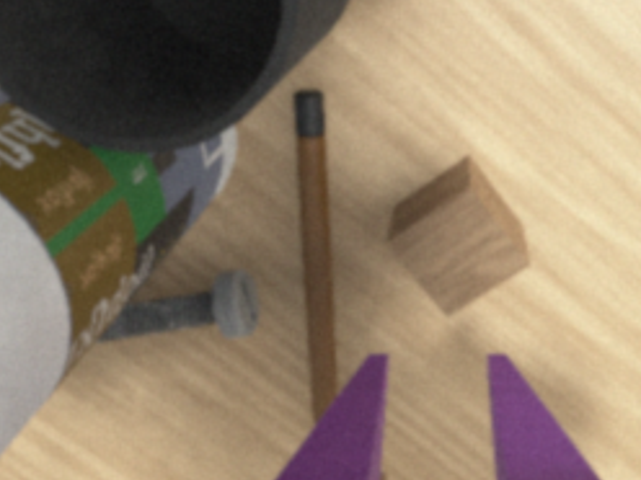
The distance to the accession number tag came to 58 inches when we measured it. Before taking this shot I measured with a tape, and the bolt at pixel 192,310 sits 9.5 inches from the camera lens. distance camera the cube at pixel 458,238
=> approx. 8 inches
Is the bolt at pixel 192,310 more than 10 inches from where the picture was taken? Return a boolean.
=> false
